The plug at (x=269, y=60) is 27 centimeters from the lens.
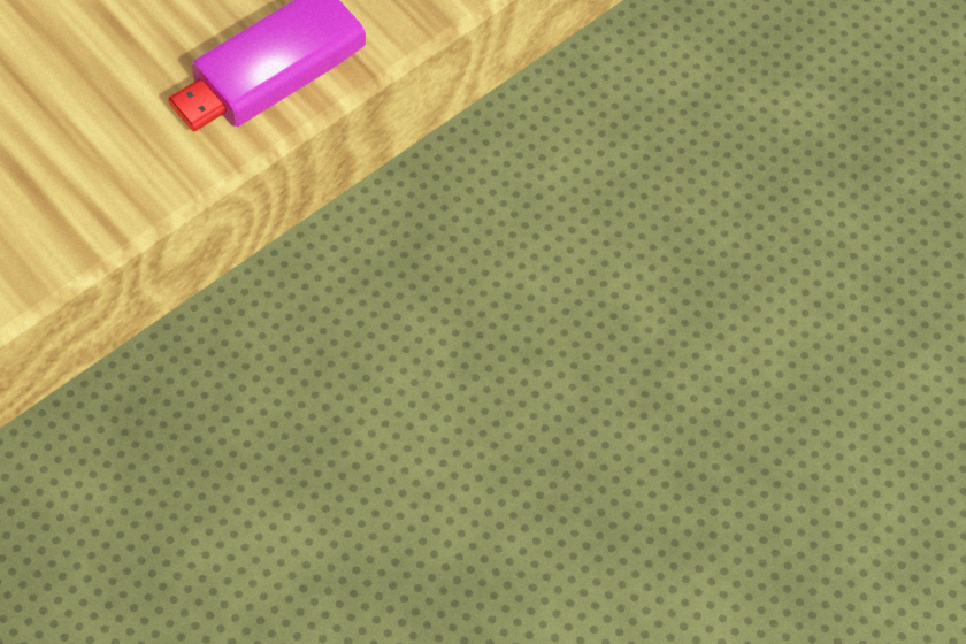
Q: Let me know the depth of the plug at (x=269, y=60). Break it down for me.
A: Distance ≈ 27.0 cm (your figure)
So the depth is 27.0 cm.
